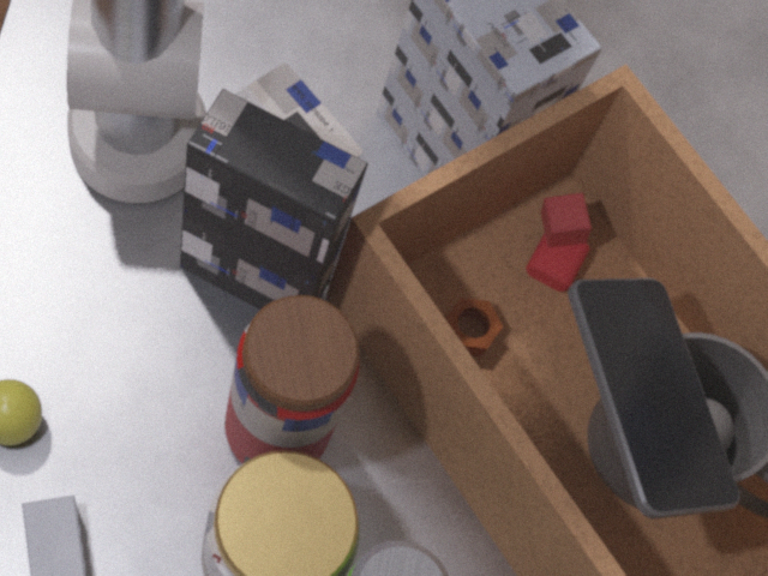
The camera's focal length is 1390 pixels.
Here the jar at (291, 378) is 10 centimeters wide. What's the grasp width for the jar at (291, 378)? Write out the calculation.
True span ≈ 10.0 cm (from the question)
No estimate is needed, so the answer is 10.0 cm.
